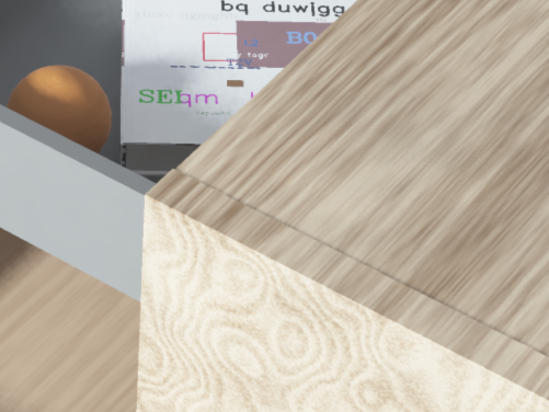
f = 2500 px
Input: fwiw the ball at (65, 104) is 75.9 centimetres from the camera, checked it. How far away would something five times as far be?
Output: 379.5 centimetres.
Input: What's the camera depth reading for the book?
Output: 82.4 centimetres.
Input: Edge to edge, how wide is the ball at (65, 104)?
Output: 3 centimetres.
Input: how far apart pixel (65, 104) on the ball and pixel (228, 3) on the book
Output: 9 centimetres.
